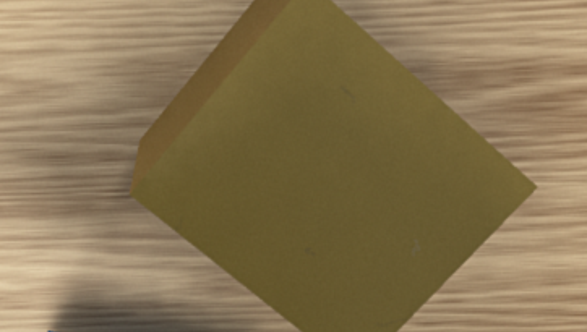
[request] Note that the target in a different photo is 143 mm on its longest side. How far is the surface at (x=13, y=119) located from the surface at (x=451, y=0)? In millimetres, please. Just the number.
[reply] 99
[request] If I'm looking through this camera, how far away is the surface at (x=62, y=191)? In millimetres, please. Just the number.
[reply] 170
